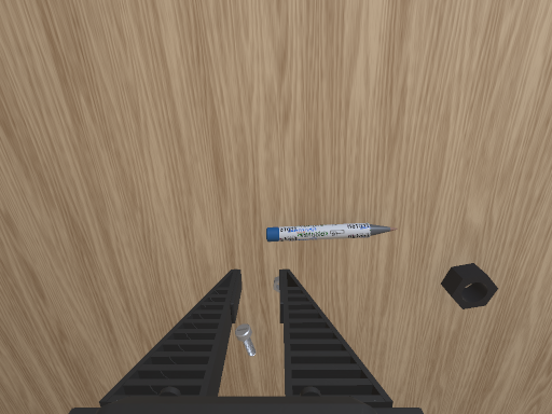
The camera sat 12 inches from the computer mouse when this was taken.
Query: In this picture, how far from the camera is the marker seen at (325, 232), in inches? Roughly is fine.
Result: about 8 inches
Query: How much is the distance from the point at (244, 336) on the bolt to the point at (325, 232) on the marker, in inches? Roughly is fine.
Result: about 5 inches
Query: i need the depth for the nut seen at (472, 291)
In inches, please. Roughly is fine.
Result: about 9 inches
